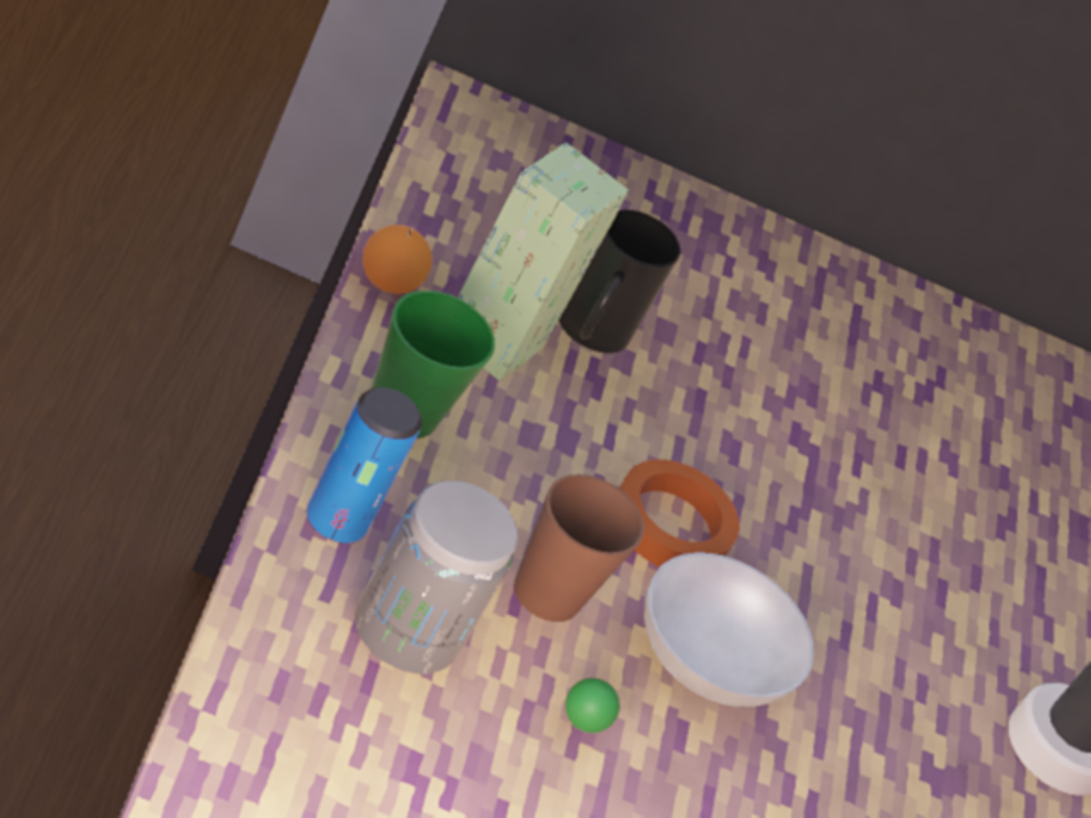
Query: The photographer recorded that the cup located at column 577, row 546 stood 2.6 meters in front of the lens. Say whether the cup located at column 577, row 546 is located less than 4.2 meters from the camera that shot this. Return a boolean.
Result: True
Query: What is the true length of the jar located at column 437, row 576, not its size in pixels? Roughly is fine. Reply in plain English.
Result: The overall length of the jar located at column 437, row 576 works out to 0.2 meters.
